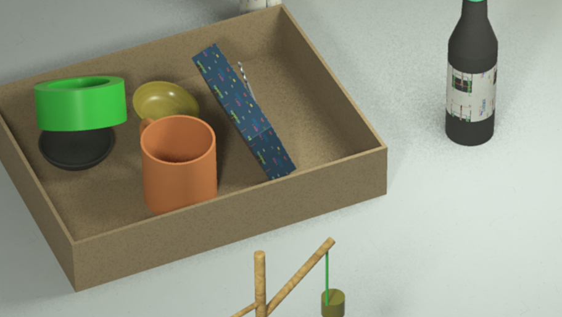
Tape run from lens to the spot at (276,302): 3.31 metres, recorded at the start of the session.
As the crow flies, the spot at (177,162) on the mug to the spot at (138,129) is 0.1 metres.
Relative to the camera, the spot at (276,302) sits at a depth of 3.31 metres.
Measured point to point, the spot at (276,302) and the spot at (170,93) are 0.64 metres apart.
